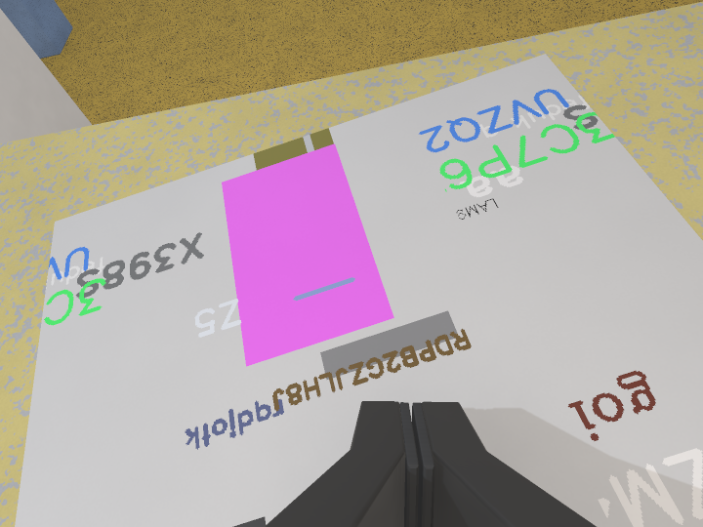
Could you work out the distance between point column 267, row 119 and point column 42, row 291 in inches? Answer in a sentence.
It's about 4.4 inches.
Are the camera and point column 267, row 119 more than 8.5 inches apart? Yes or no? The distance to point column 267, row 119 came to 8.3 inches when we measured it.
no
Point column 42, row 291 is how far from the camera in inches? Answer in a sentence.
That's 7.3 inches.
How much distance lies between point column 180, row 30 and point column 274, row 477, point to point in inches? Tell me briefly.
65.2 inches
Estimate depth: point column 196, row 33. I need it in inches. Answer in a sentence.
The depth is 59.6 inches.
